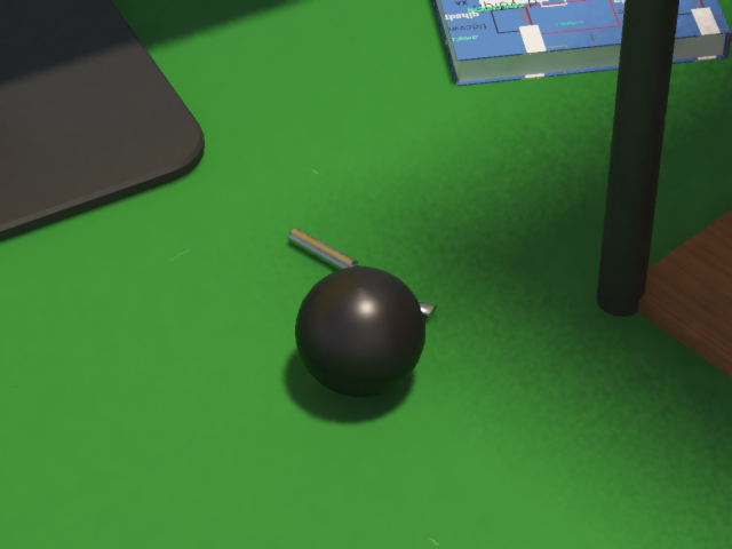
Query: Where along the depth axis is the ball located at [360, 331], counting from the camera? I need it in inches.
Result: approx. 34.8 inches
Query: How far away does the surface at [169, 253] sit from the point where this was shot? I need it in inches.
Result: approx. 39 inches
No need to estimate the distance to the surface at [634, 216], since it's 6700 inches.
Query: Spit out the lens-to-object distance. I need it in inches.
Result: About 35.9 inches, going by the photo. Is 6700 inches a typo?
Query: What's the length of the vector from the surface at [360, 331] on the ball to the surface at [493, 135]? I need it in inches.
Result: approx. 7.8 inches
